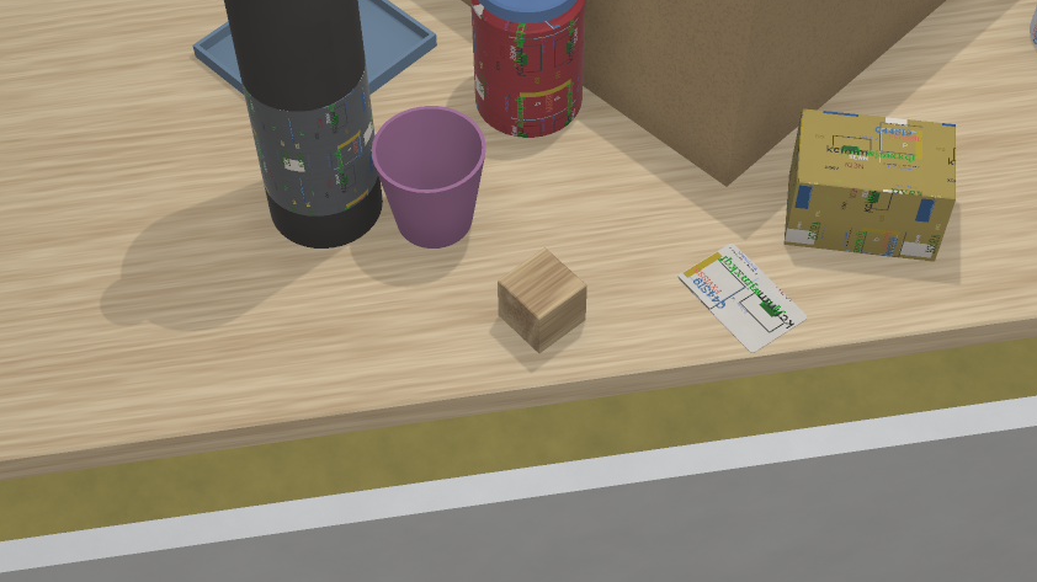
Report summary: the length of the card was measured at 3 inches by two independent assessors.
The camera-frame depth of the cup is 45 inches.
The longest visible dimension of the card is 3 inches.
